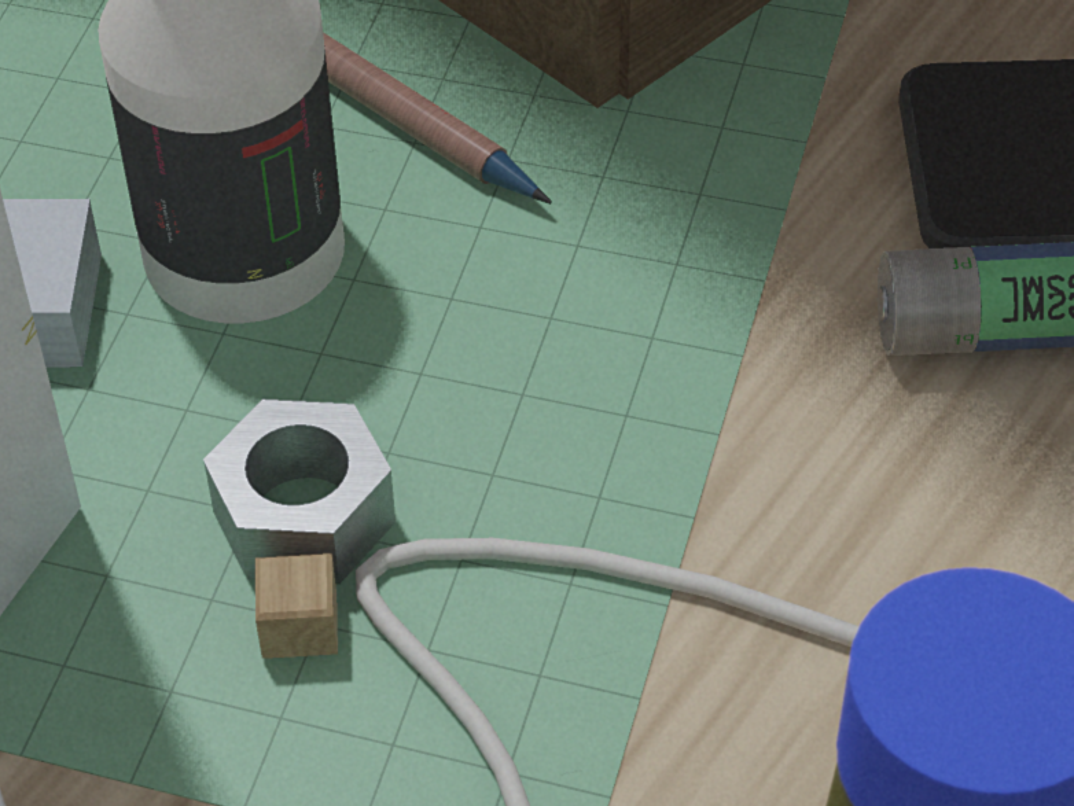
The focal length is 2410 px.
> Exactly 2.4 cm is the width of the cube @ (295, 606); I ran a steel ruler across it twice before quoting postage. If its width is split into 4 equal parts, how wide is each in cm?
0.6 cm.
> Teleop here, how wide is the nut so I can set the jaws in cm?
~5.8 cm.
